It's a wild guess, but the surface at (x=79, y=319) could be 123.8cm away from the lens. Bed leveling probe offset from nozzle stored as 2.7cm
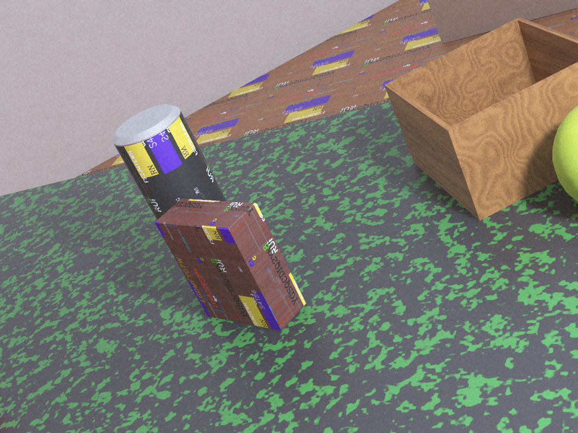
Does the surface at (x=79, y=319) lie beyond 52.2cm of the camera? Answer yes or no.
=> Yes.
